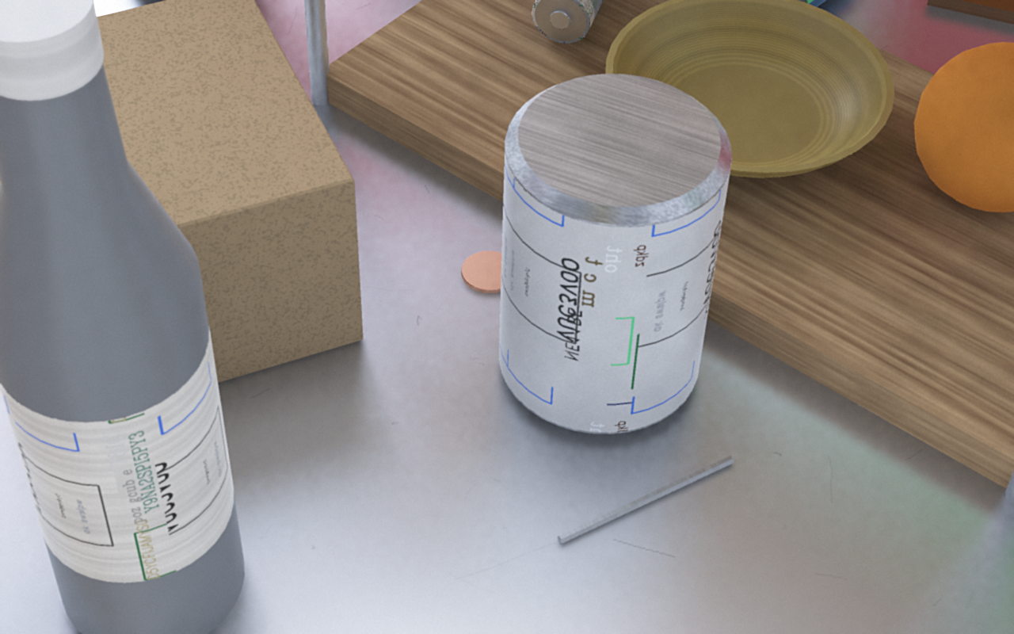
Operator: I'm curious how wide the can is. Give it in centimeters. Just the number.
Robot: 7.1
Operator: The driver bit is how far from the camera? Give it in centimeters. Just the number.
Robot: 58.9
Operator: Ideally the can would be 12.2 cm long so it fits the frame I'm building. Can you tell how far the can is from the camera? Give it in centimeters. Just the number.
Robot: 54.1
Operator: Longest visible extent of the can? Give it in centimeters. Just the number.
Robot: 12.6
